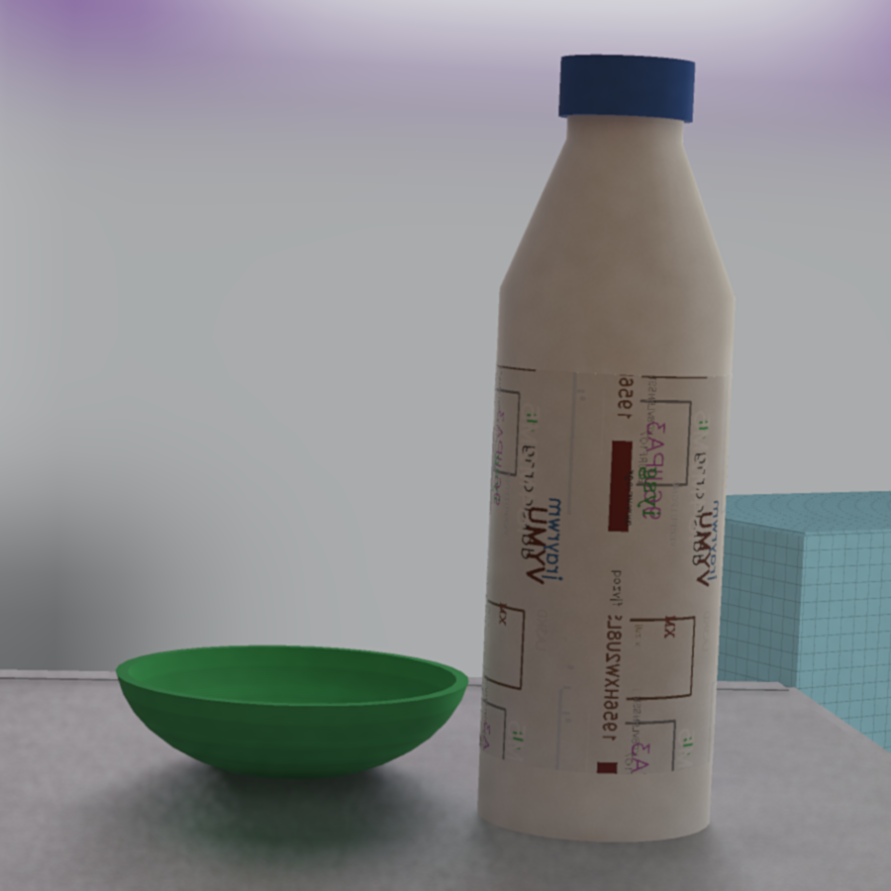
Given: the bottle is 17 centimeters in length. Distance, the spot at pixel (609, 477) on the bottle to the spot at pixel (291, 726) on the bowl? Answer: 9.7 centimeters.
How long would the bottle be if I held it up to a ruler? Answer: 17 centimeters.
